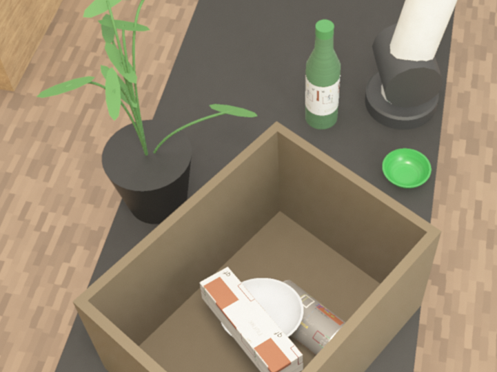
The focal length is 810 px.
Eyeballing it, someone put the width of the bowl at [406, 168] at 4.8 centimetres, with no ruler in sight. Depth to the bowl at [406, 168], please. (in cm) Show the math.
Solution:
Physical span ≈ 8.3 cm
Opposite edges: (382, 168), (430, 168)
Span in the image = 430 − 382 = 48 px
Distance from the camera = focal length × physical span / span in the image = 810 × 8.3 / 48 = 140.1 cm
